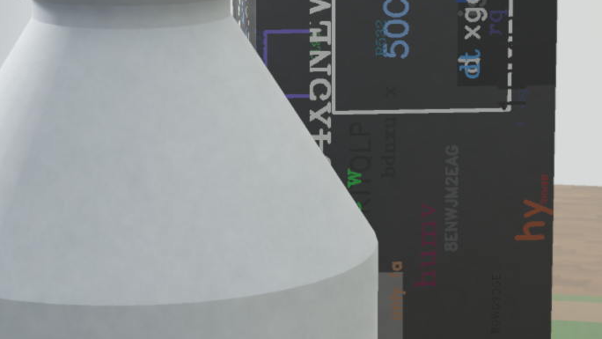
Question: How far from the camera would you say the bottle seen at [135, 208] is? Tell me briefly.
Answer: Estimated at 26 centimeters.

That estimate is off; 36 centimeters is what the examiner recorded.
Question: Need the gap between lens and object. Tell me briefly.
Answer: 36 centimeters.

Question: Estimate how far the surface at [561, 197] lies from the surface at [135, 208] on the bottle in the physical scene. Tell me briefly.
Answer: Straight line: 638.9 centimeters.

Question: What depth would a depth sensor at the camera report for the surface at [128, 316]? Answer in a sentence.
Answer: It's 35.4 centimeters away.

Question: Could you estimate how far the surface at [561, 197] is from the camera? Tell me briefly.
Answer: Depth: 669.3 centimeters.

